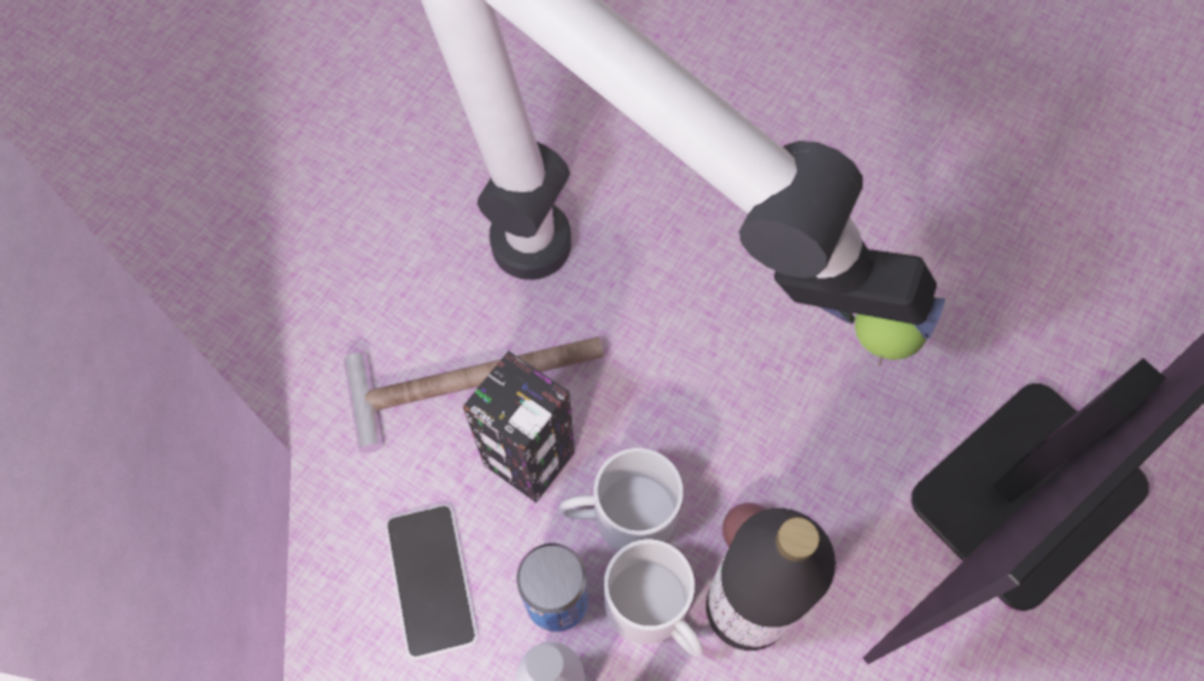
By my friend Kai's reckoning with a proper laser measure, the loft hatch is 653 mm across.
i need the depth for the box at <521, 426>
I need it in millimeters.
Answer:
Estimated at 962 mm.
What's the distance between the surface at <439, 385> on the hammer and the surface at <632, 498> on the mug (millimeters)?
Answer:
246 mm
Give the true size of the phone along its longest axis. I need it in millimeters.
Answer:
About 150 mm.
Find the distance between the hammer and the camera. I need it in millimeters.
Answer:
1156 mm, roughly.
